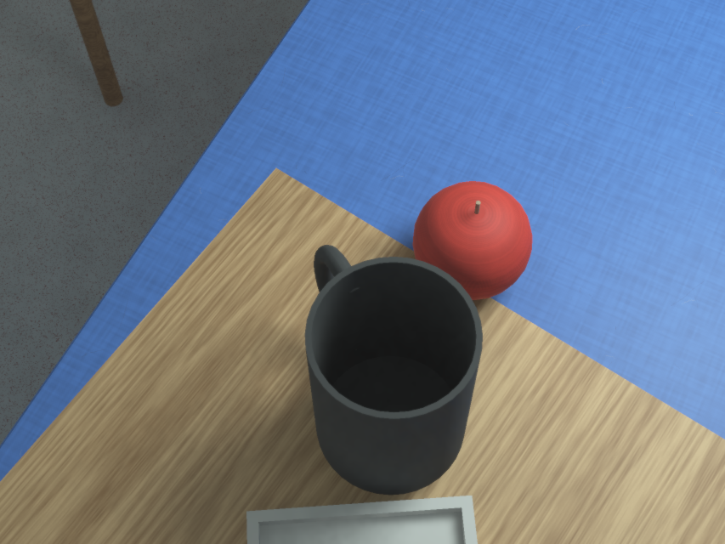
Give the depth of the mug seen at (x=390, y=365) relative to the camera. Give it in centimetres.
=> 63.3
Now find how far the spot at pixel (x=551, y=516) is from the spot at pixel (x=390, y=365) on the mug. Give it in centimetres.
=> 11.9
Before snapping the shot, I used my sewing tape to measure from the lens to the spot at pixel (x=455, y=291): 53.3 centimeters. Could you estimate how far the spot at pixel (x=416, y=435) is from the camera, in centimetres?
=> 52.5
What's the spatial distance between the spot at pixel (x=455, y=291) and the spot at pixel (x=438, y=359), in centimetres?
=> 8.8
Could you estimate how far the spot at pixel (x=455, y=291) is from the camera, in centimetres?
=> 53.3
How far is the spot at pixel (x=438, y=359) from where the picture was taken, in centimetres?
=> 61.3
